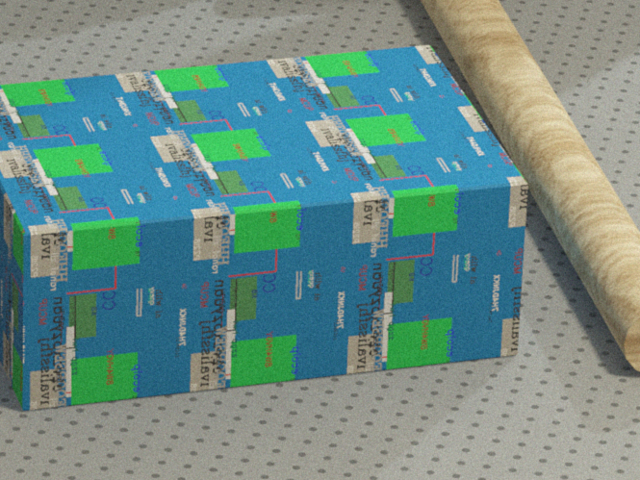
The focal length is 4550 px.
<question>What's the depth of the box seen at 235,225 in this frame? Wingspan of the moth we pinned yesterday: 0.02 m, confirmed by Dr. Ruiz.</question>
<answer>about 1.43 m</answer>
